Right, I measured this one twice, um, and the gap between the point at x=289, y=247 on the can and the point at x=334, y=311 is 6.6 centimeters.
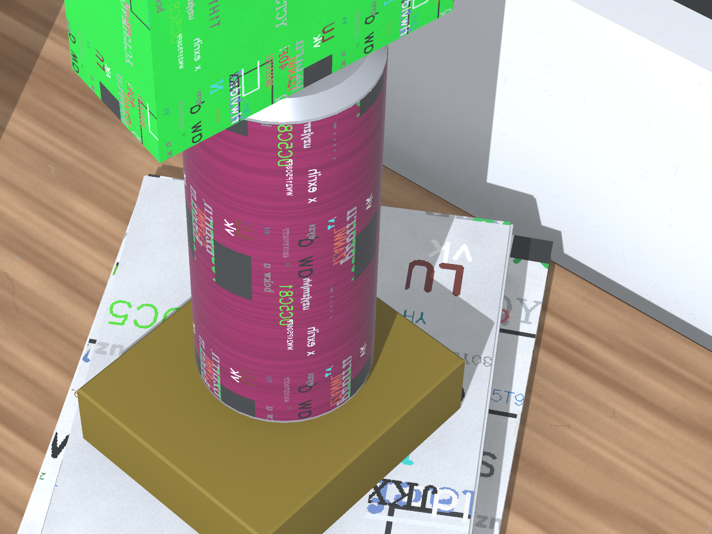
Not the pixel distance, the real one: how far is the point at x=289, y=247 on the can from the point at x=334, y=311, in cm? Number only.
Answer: 6.6
